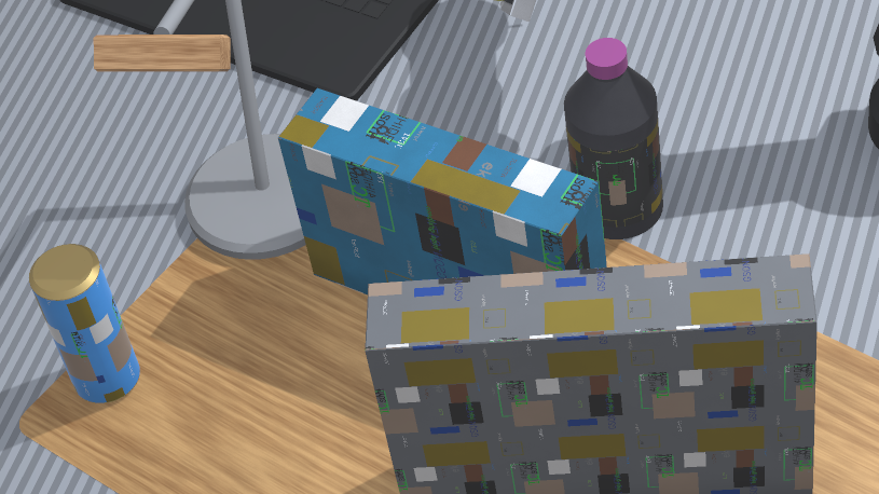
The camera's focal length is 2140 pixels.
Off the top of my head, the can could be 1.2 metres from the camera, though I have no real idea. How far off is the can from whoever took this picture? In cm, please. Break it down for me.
Physical size: about 5.1 cm
Opposite edges: (53, 336), (117, 311)
Size in the image = sqrt((117 - 53)^2 + (336 - 311)^2) = 69 px
Depth = focal length * physical size / size in the image = 2140 * 5.1 / 69 = 158.2 cm
